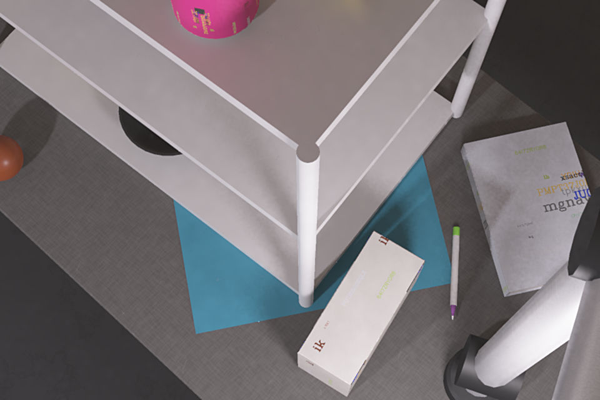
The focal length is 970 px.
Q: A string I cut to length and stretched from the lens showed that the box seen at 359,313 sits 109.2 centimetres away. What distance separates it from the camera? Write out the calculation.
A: Depth = 109.2 cm (your figure)
So the depth is 109.2 cm.
